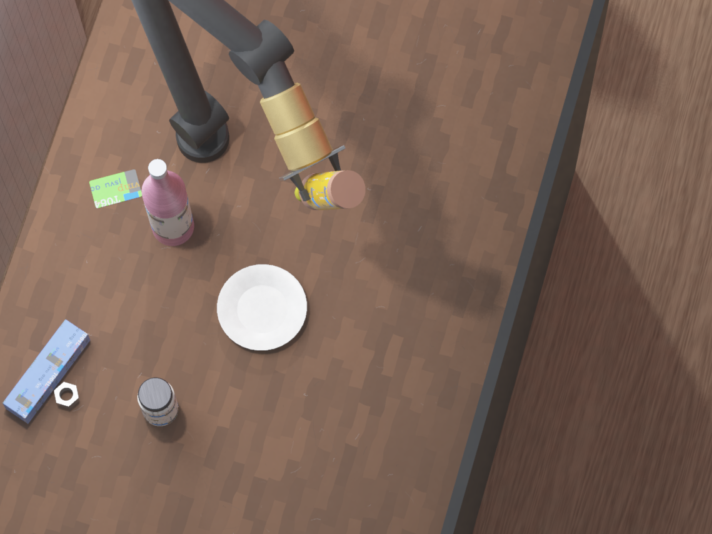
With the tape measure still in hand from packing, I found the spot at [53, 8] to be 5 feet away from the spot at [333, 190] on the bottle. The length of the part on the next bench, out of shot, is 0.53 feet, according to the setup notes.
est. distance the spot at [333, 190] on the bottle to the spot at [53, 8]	5 feet
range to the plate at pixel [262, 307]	15 feet
